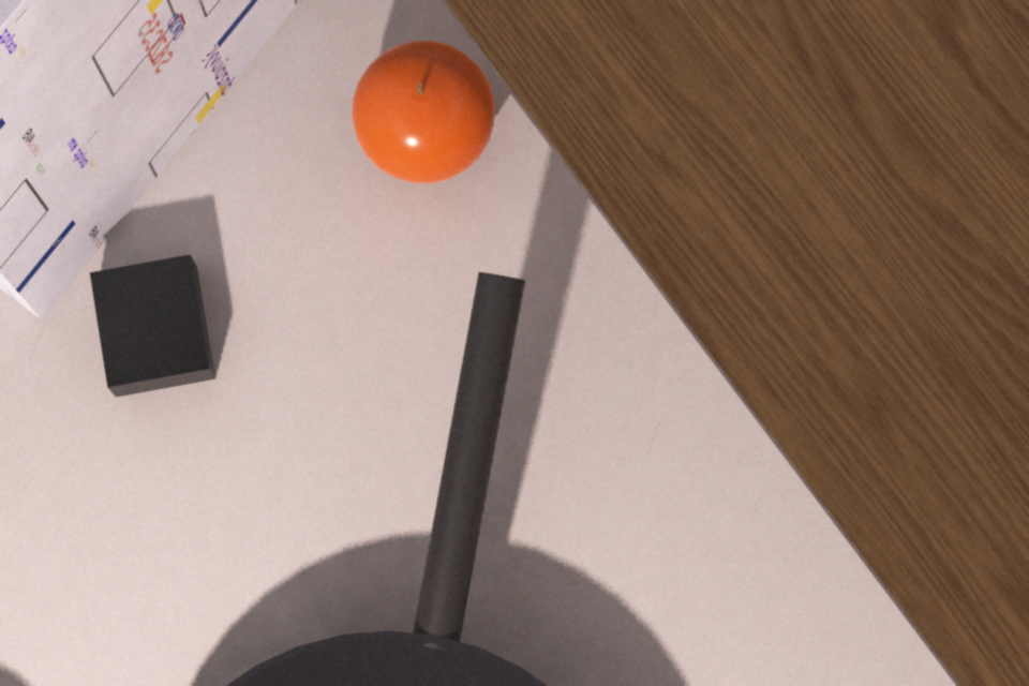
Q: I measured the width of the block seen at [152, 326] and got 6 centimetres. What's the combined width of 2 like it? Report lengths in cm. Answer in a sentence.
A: That comes to 12 centimetres.
